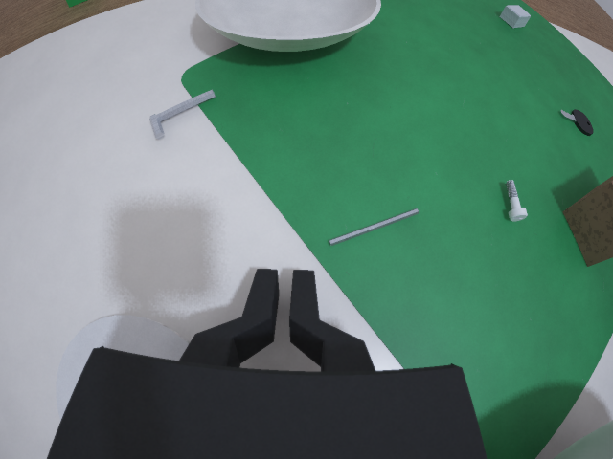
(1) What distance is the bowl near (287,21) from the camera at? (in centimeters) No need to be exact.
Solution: It's 20 centimetres away.
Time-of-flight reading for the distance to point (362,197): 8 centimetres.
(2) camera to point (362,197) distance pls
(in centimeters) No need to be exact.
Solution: The camera is 8 centimetres from point (362,197).
